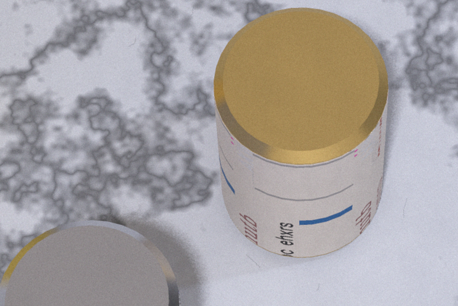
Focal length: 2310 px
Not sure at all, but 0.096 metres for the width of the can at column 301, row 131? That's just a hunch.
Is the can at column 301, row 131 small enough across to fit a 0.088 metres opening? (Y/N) Y
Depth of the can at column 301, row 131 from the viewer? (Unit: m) 0.962
